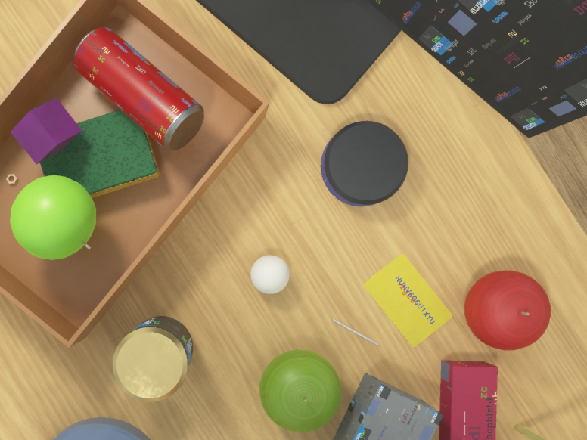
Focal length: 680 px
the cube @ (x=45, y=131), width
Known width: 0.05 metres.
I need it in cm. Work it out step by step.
True size ≈ 5.0 cm, as given
There's nothing to calculate: the width is 5.0 cm.
